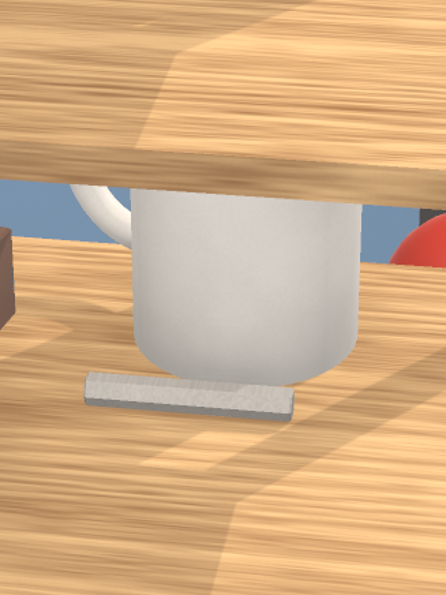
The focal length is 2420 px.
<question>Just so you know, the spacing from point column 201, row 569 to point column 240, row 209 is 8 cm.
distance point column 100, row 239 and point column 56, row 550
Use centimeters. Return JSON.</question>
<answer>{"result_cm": 59}</answer>
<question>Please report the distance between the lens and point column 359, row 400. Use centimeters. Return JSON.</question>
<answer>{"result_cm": 52}</answer>
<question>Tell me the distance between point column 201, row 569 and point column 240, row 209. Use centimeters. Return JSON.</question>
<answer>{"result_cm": 8}</answer>
